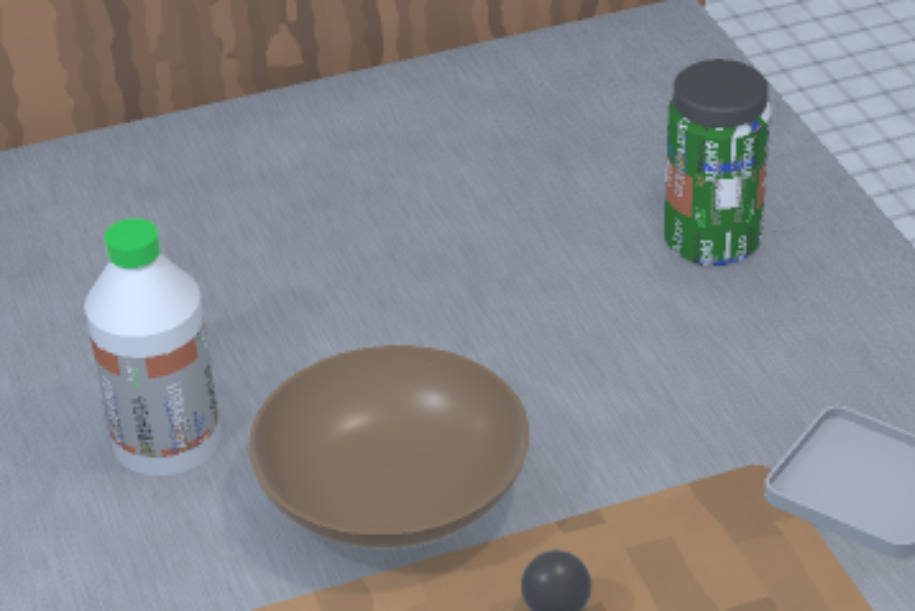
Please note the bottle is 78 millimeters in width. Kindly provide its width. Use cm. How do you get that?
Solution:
True size = 7.8 cm (given)
There's nothing to calculate: the width is 7.8 cm.
